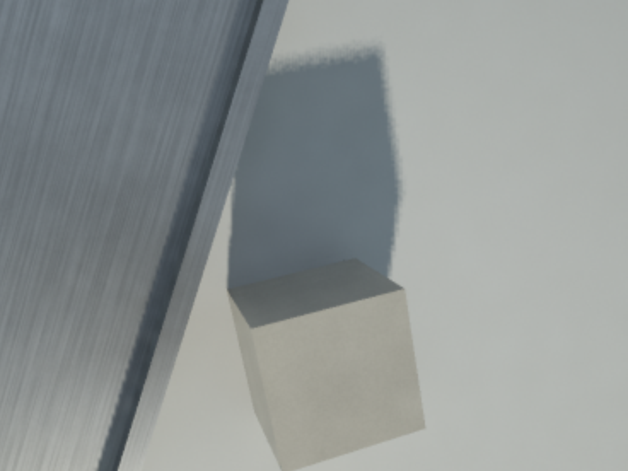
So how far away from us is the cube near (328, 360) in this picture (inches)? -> 7.8 in
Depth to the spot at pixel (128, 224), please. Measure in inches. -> 8.6 in
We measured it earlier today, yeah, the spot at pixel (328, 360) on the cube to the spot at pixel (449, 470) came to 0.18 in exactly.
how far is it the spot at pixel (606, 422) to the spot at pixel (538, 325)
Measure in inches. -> 2.3 in
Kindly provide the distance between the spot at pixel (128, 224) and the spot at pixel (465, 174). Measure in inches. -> 4.5 in
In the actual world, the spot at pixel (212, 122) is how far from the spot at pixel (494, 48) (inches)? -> 3.9 in
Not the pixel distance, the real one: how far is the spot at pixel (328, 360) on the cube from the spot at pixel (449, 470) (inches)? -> It looks closer to 4 in, so I'd double-check that 0.18 in.
